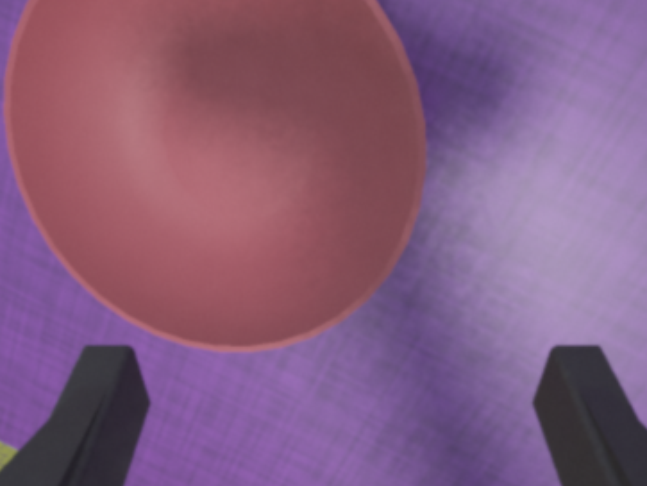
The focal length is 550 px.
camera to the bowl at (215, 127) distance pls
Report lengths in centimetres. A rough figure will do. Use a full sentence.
The bowl at (215, 127) has a depth from the camera of 27 centimeters.
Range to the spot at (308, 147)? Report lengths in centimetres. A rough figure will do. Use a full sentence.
Along the camera's viewing axis, the spot at (308, 147) is 26 centimeters out.
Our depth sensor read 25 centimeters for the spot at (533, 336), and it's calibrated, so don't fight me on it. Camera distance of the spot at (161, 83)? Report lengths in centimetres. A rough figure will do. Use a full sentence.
The range from the camera to the spot at (161, 83) is 24 centimeters.
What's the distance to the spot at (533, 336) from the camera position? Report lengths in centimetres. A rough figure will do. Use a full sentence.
The distance from the camera to the spot at (533, 336) is 25 centimeters.
